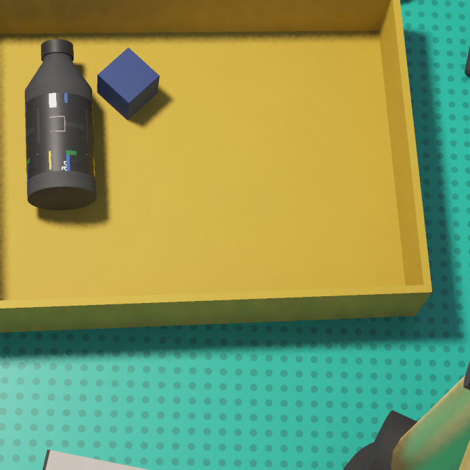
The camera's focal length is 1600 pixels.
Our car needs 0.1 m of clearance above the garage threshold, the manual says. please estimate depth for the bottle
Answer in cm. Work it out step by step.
Real size ≈ 15.8 cm
Edge pixels: (56, 39), (62, 209)
Size in pixels = √((62 - 56)² + (209 - 39)²) = 170 px
Distance from the camera = focal length · real size / size in pixels = 1600 · 15.8 / 170 = 148.7 cm
